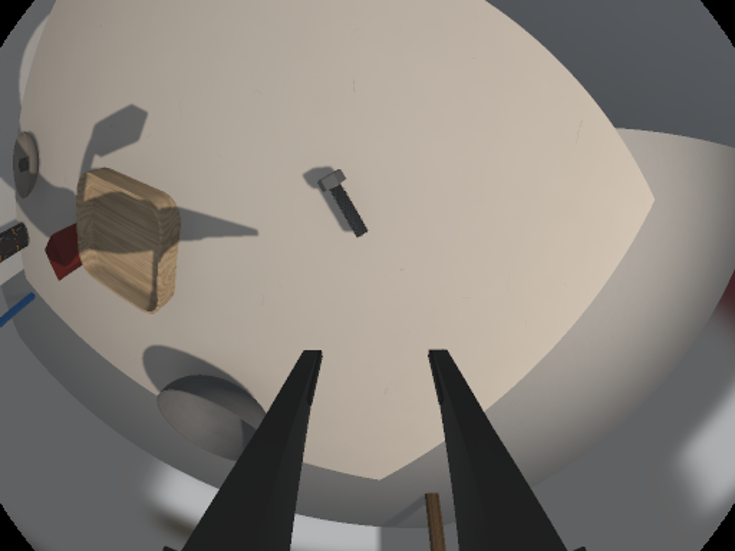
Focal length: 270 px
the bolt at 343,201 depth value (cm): 20.4
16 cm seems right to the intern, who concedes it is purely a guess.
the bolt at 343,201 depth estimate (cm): 20.4
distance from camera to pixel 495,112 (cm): 17.9
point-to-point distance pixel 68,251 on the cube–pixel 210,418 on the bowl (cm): 33.5
